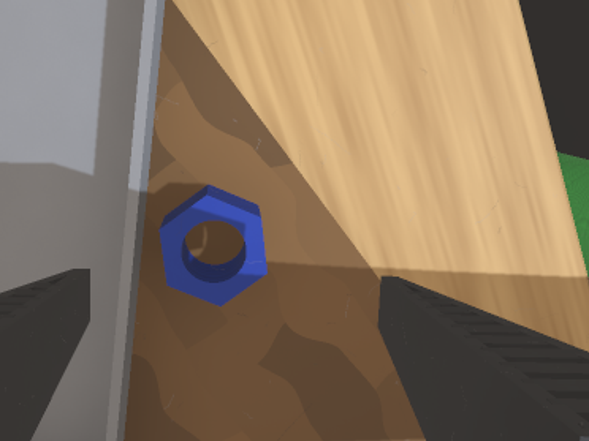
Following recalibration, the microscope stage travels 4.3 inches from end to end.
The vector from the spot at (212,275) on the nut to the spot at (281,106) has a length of 2.9 inches.
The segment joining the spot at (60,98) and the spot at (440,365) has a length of 6.6 inches.
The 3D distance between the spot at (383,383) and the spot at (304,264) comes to 2.6 inches.
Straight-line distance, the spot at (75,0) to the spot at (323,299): 6.2 inches.
